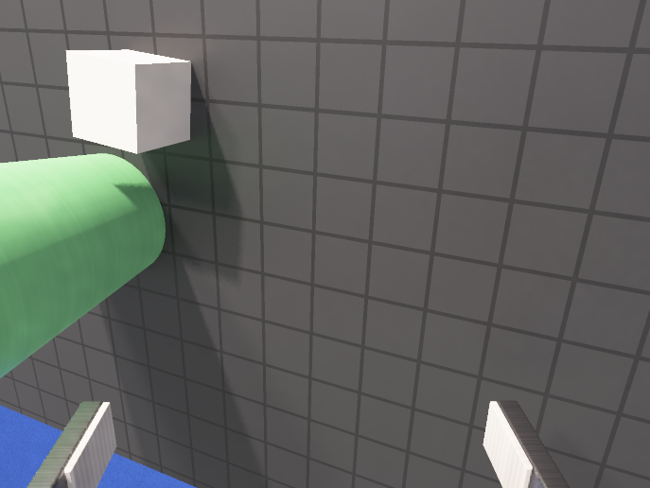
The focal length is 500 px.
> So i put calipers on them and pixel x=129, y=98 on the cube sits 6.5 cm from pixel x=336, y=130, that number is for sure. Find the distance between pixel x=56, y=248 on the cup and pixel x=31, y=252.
~0.8 cm
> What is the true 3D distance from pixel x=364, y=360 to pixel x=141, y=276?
~10.4 cm
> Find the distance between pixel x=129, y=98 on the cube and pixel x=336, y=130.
6.5 cm
